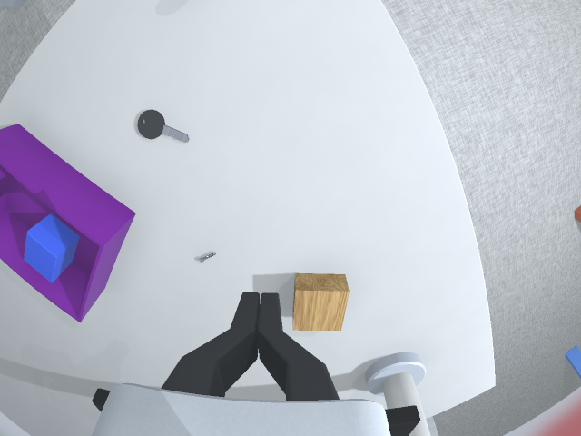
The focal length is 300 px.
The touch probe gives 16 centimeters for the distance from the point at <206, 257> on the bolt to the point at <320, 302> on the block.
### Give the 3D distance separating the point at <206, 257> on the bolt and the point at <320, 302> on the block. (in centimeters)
16 centimeters

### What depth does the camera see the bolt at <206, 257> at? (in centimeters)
38.6 centimeters

